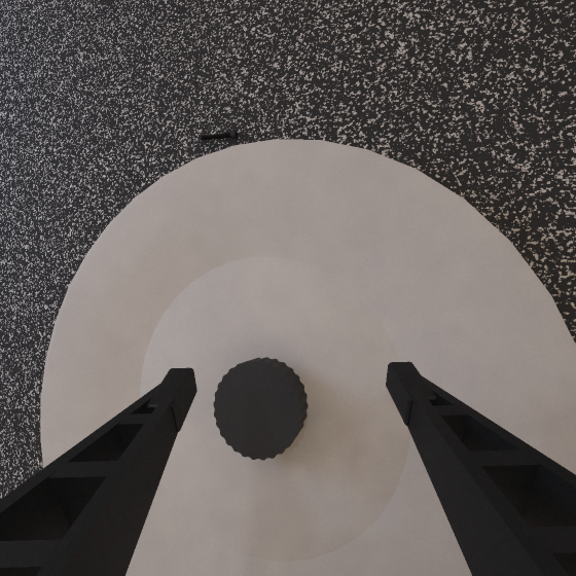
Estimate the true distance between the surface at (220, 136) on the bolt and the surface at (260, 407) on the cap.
15.7 centimeters
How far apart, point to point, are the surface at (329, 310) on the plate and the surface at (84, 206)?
19.5 centimeters
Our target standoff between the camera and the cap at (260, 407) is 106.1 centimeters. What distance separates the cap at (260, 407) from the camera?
13.1 centimeters
